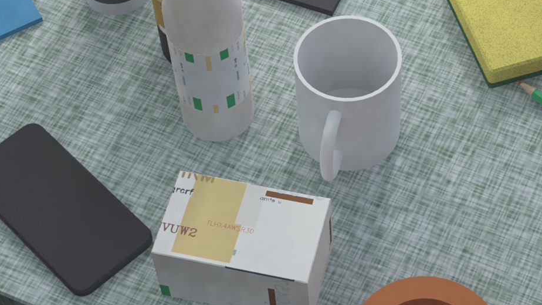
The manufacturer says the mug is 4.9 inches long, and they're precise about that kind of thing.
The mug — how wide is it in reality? 3.2 inches.
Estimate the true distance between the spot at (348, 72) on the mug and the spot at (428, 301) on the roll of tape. 8.6 inches.
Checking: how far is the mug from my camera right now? 45.1 inches.
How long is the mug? 4.9 inches.
